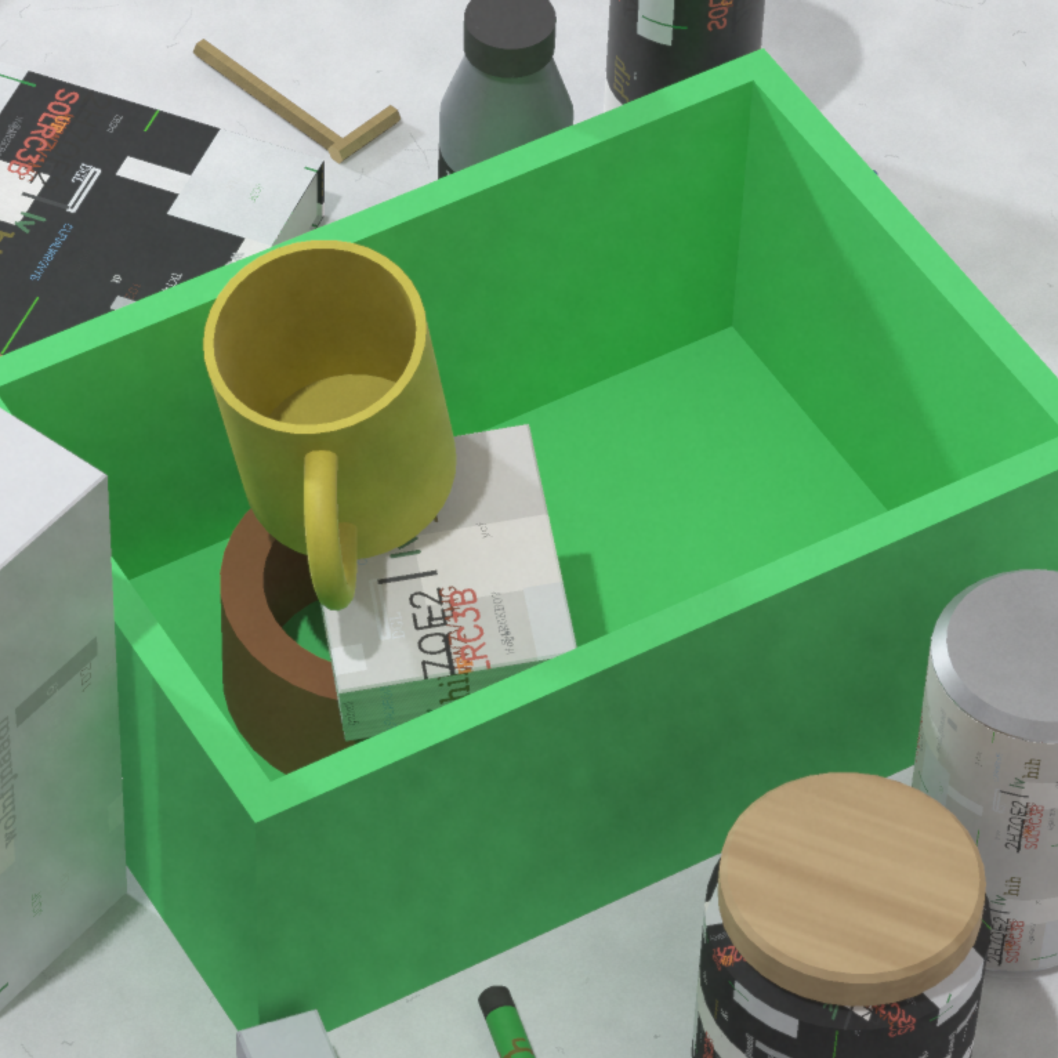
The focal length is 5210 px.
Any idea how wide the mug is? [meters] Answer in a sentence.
The width across the mug works out to 0.07 m.

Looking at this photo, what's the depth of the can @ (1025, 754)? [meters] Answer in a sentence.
The z-distance from the camera to the can @ (1025, 754) is 1.52 m.

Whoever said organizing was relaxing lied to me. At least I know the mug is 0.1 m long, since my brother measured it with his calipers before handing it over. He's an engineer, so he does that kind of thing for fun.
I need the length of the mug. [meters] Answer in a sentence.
The true length of the mug, not its pixel size, is 0.1 m.

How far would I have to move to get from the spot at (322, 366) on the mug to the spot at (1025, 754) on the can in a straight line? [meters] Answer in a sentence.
As the crow flies, the spot at (322, 366) on the mug to the spot at (1025, 754) on the can is 0.26 m.

